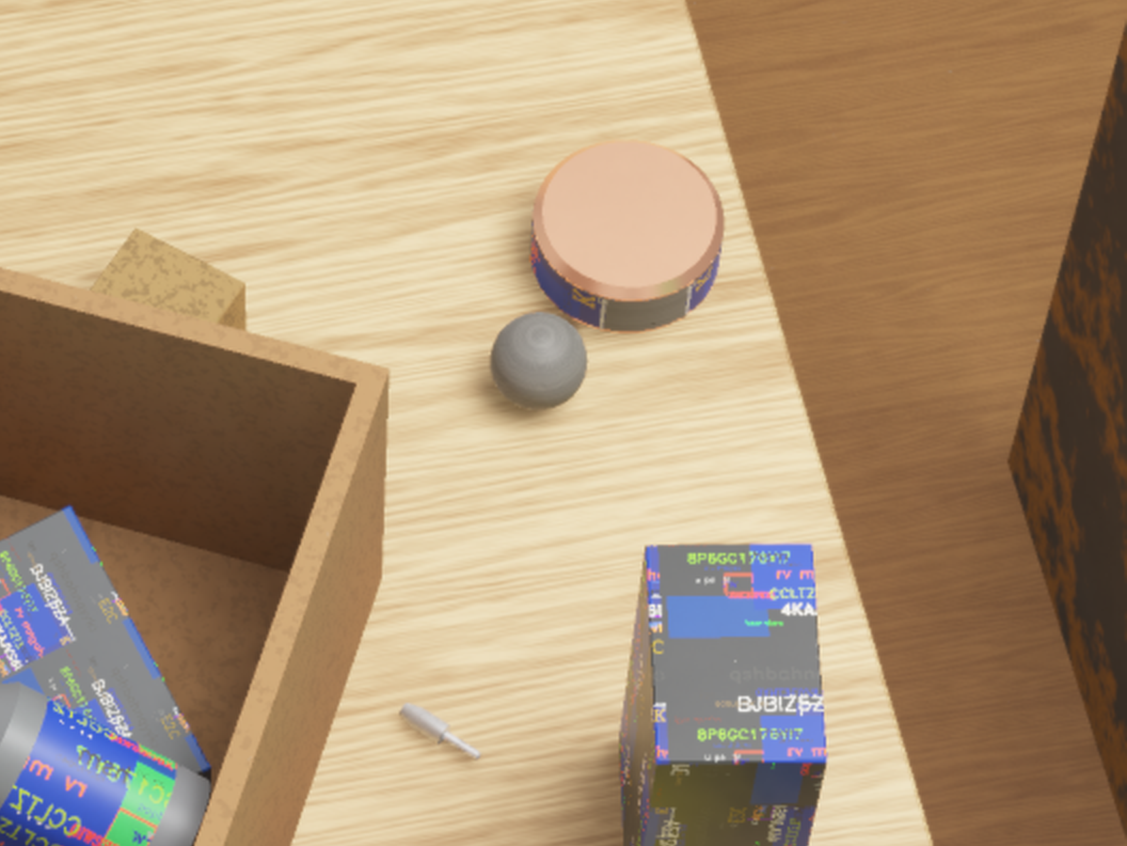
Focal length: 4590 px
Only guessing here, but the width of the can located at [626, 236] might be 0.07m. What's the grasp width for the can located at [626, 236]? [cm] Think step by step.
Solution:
Depth ≈ 202.5 cm
Edge pixels: (533, 223), (719, 249)
Span in the image = sqrt((719 - 533)^2 + (249 - 223)^2) = 188 px
Actual span = depth * span in the image / focal length = 202.5 * 188 / 4590 = 8.3 cm
